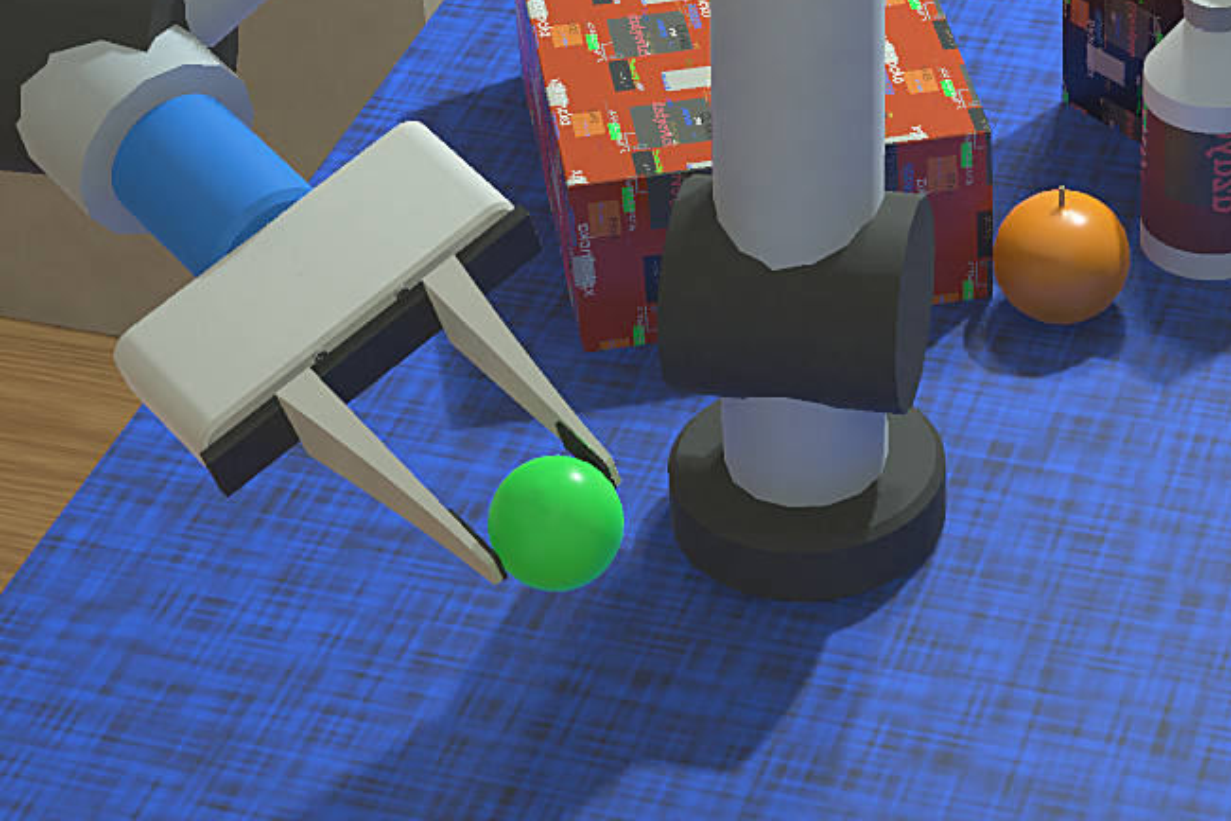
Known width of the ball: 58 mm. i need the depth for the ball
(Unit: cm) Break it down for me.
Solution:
Actual size ~ 5.8 cm (given)
Edges: (488, 524), (623, 524)
Size in the image = 623 - 488 = 135 px
Focal length ~ 3610 px
Distance from the camera = focal length * actual size / size in the image = 3610 * 5.8 / 135 = 155.1 cm
